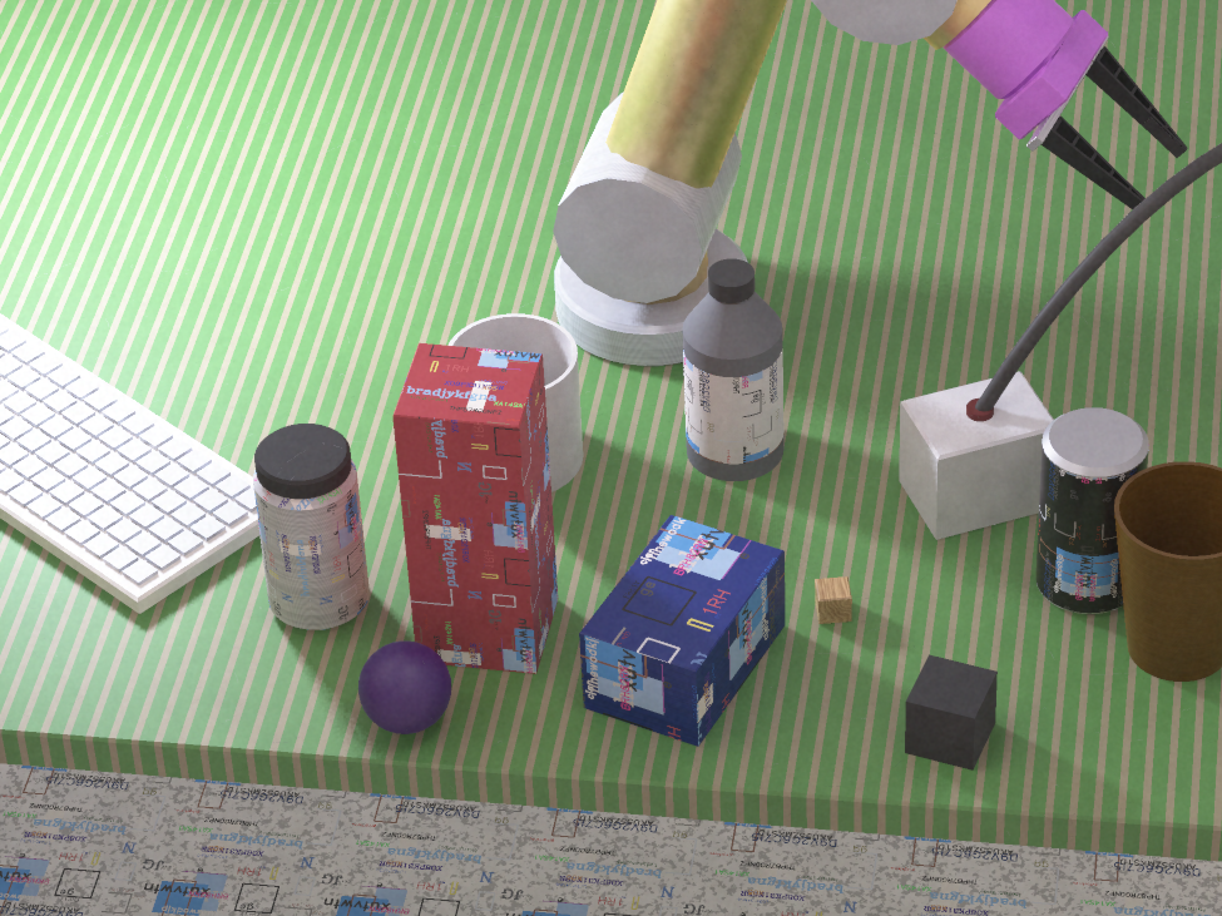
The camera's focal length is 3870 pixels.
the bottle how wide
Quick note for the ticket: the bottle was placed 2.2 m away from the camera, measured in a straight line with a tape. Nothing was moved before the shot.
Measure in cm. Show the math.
Depth ≈ 220.0 cm (from the question)
Endpoints: (684, 369), (782, 369)
Apparent size = 782 - 684 = 98 px
Real size = depth · apparent size / focal length = 220.0 · 98 / 3870 = 5.6 cm
